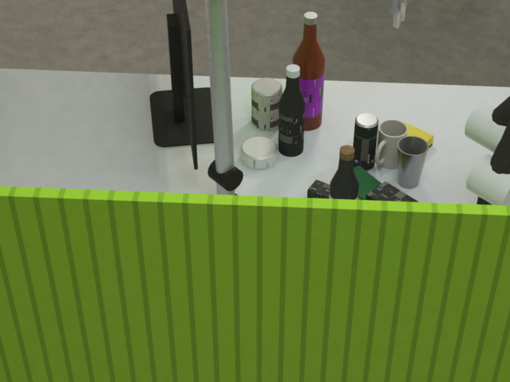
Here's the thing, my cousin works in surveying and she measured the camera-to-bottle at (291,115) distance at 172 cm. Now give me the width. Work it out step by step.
Distance = 172.0 cm (given)
Edge pixels: (278, 110), (304, 111)
Span in pixels = √((304 − 278)² + (111 − 110)²) = 26 px
Focal length ≈ 1000 px
Actual span = distance × span in pixels / focal length = 172.0 × 26 / 1000 = 4.5 cm
